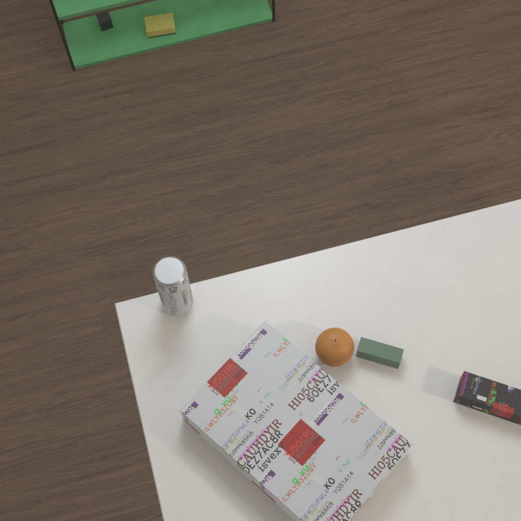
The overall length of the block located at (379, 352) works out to 0.07 m.
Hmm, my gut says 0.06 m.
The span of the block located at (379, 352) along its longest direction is 0.07 m.
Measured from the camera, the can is 1.51 m away.
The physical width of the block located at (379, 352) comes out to 0.03 m.
